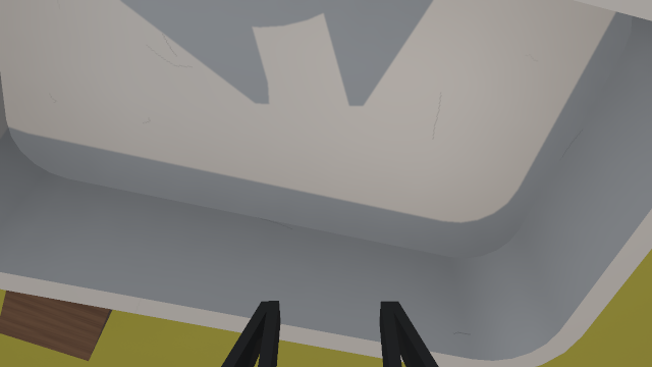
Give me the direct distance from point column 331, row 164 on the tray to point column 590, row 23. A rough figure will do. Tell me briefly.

My estimate is 0.08 m.

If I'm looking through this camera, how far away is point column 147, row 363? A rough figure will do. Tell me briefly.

Estimated at 0.24 m.

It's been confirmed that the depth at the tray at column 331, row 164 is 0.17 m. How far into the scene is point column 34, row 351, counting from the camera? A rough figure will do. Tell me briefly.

It's 0.24 m away.

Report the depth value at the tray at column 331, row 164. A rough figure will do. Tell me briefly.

The stated value is 0.17 m.

